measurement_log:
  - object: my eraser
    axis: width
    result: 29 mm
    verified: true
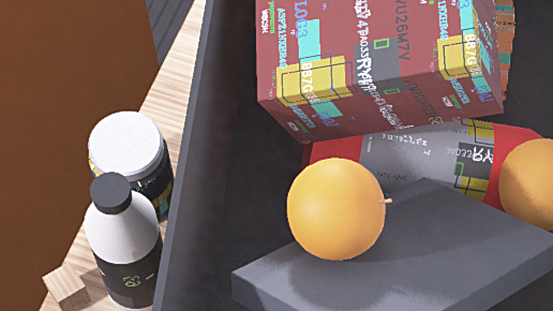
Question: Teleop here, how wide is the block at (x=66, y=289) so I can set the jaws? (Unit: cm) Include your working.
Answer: Distance ~ 112.3 cm
Opposite edges: (52, 298), (81, 280)
Size in the image = sqrt((81 - 52)**2 + (298 - 280)**2) = 34 px
Focal length ~ 1340 px
Real size = distance * size in the image / focal length = 112.3 * 34 / 1340 = 2.8 cm
